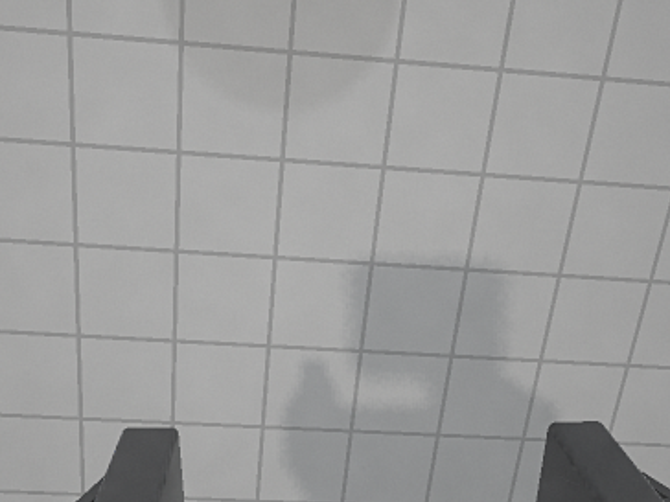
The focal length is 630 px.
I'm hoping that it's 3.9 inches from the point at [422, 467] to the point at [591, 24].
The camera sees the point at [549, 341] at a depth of 9.9 inches.
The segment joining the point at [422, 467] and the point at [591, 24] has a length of 7 inches.
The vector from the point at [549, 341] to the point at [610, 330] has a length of 0.9 inches.
